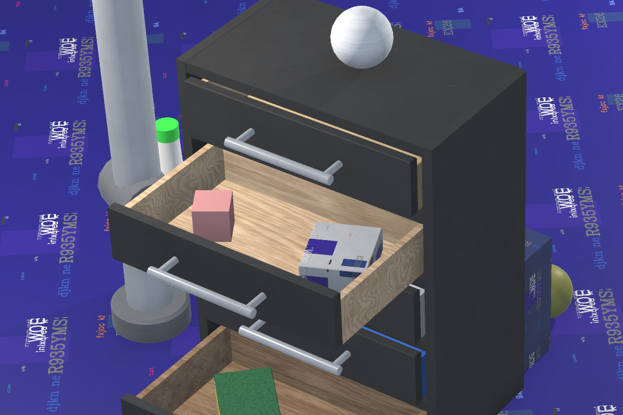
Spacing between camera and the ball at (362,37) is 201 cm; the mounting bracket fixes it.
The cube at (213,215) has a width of 4 cm.
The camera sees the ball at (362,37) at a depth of 201 cm.
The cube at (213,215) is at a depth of 205 cm.
